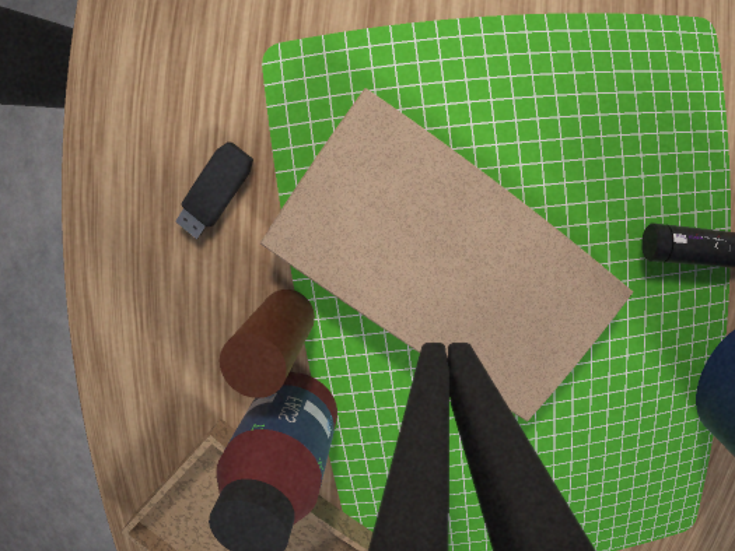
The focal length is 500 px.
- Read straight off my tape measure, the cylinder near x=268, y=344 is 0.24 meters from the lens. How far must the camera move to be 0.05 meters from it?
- 0.19 meters
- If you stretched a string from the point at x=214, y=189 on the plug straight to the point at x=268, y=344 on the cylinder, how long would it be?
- 0.11 meters
